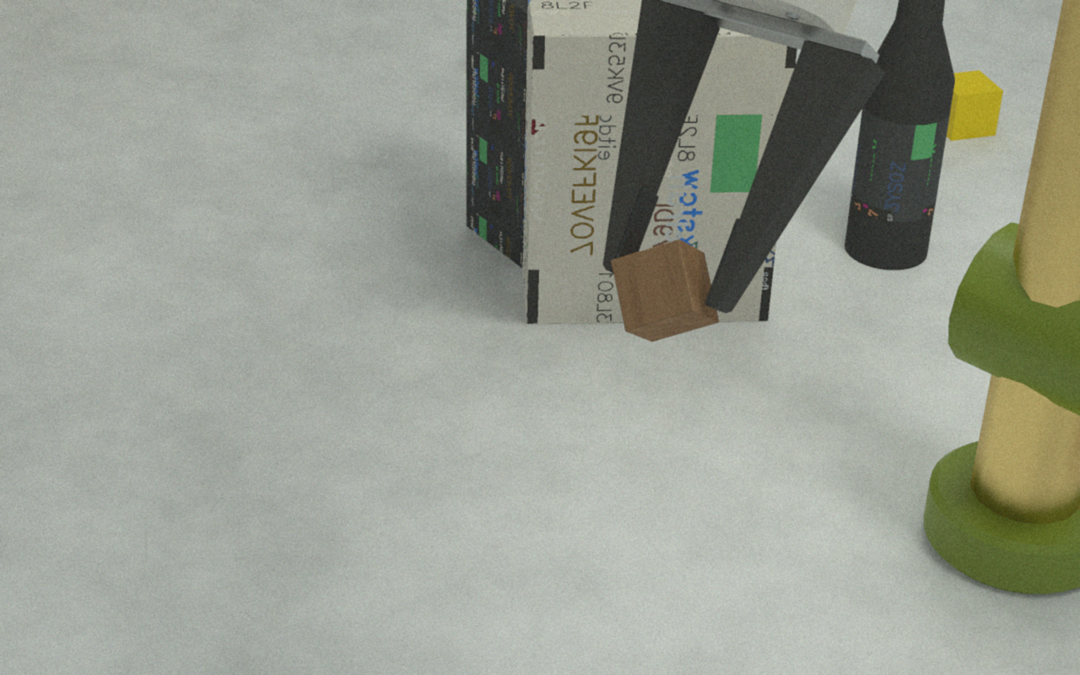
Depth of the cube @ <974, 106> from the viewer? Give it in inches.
Around 57.8 inches.
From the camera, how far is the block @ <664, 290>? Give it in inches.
Around 26.1 inches.
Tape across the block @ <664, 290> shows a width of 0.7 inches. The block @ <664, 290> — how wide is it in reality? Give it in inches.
0.7 inches.
